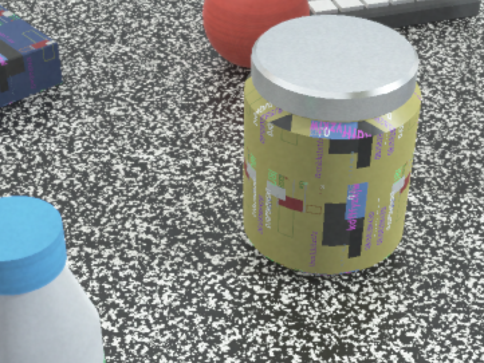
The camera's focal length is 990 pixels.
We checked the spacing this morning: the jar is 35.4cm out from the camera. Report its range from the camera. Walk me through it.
Depth ≈ 35.4 cm (given)
No estimate is needed, so the answer is 35.4 cm.
